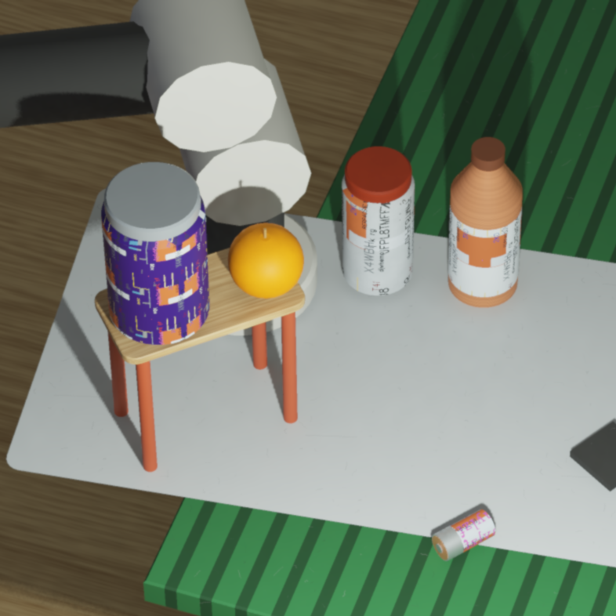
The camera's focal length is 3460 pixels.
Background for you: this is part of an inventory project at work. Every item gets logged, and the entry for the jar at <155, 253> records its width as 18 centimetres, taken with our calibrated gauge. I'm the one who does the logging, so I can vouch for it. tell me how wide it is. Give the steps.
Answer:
Actual span ≈ 18.0 cm (given)
Answer: 18.0 cm
